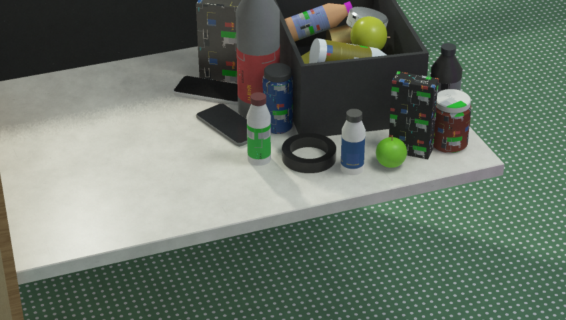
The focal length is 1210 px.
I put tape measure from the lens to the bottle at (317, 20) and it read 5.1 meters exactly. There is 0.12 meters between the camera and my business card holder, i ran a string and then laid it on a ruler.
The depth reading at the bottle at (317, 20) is 5.1 meters.
